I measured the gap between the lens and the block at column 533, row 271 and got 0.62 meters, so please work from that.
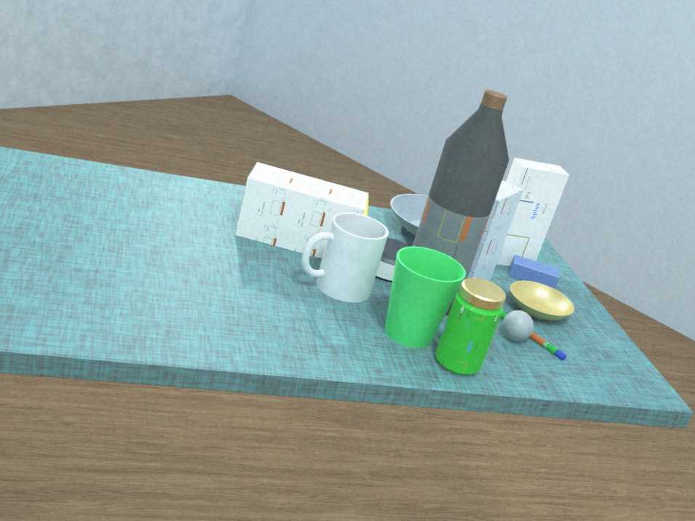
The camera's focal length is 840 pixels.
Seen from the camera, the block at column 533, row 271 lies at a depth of 0.62 meters.
